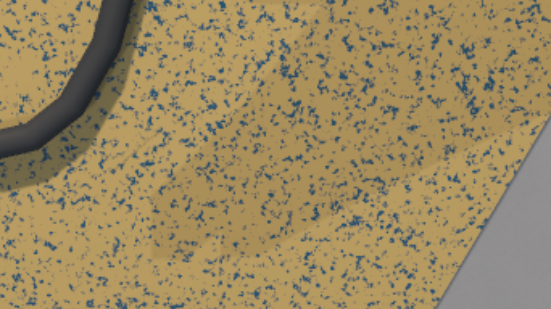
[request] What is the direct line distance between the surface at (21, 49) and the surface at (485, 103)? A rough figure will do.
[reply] 8 centimeters
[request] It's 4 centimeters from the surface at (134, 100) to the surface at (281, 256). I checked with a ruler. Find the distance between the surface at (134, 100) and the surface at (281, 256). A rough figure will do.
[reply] 4 centimeters
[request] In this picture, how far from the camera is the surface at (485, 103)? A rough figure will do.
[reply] 13 centimeters
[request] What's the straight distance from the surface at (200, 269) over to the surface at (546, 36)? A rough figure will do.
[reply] 8 centimeters
